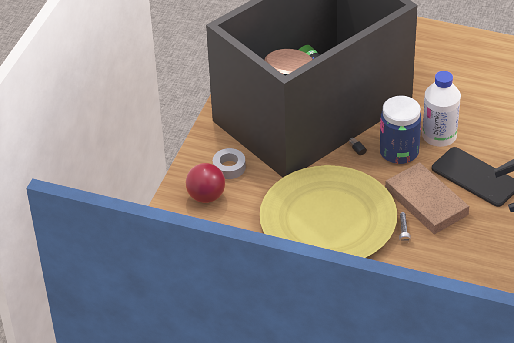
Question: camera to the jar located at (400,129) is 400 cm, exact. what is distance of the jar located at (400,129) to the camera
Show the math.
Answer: Distance from the camera: about 400.0 cm (given)
No estimate is needed, so the answer is 400.0 cm.
